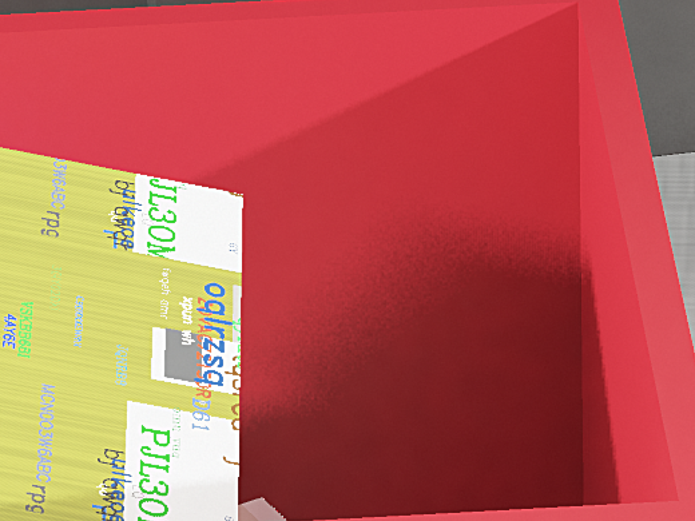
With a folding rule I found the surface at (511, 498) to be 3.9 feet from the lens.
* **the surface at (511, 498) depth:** 3.9 feet.
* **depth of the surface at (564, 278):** 3.8 feet.
